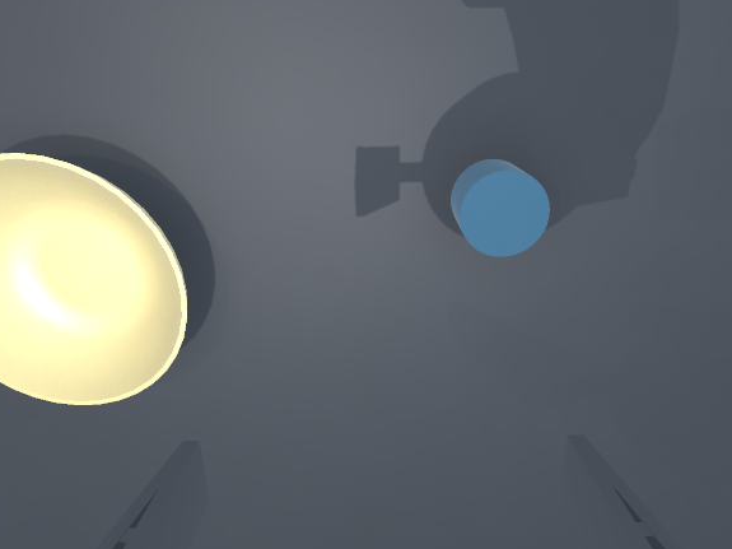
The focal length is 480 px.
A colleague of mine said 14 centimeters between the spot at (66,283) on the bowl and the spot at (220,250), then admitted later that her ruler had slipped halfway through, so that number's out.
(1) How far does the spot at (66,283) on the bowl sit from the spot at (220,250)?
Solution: 10.7 centimeters
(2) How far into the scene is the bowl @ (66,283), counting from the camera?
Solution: 32.2 centimeters
